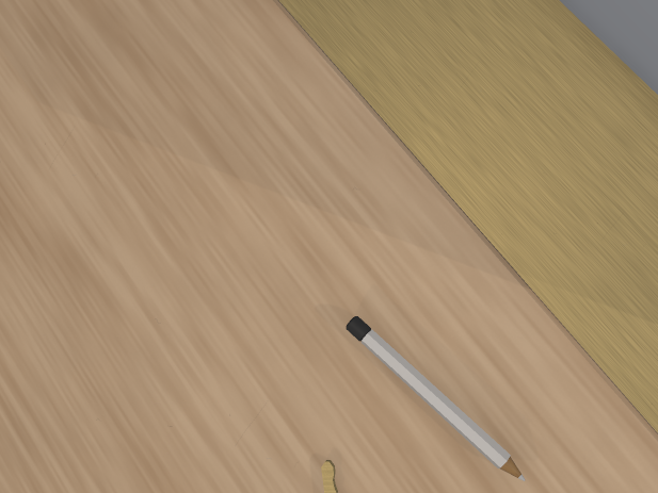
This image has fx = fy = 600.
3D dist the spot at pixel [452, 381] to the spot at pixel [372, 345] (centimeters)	4.3
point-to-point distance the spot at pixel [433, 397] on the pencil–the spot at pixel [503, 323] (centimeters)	5
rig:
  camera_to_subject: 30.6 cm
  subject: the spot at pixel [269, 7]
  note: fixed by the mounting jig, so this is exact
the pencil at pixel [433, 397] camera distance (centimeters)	26.4
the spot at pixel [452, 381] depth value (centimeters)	26.9
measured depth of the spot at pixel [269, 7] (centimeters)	30.6
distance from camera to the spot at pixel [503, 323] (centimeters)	26.3
